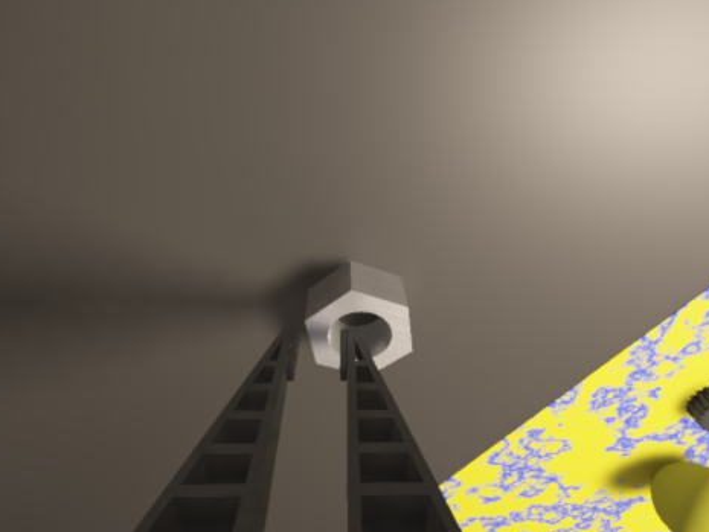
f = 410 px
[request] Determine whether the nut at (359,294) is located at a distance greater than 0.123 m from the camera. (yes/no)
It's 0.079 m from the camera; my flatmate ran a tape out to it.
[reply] no
